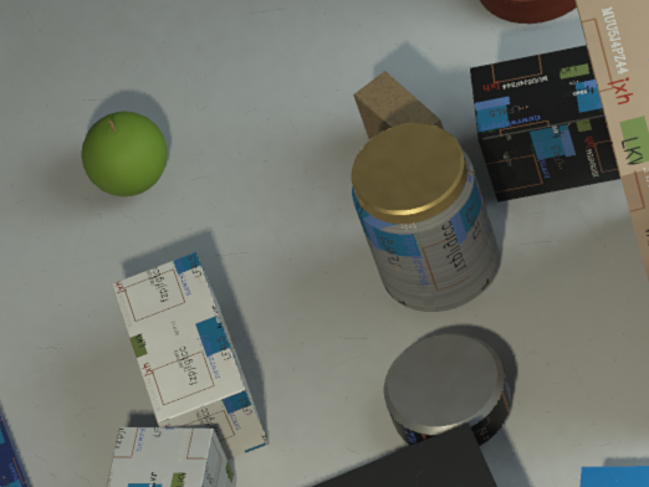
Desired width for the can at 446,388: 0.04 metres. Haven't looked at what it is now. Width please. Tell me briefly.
The true width of the can at 446,388 is 0.09 metres.
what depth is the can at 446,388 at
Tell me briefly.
Measured from the camera, the can at 446,388 is 2.57 metres away.
